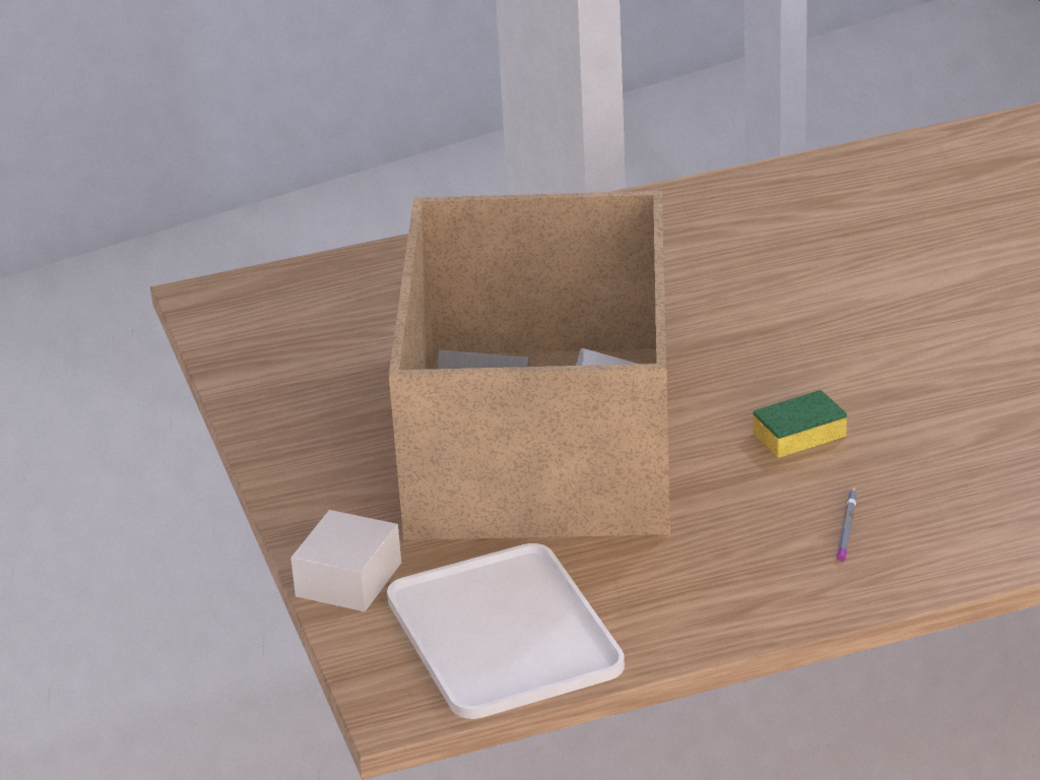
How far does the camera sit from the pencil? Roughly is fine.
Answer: 2.9 meters
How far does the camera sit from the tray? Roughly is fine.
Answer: 2.8 meters
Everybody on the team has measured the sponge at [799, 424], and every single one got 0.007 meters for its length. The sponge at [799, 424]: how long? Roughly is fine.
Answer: It looks closer to 0.1 meters, so I'd double-check that 0.007 meters.
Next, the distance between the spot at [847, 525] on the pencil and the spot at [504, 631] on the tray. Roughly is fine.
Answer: 0.4 meters
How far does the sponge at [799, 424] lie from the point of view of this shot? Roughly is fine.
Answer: 3.1 meters
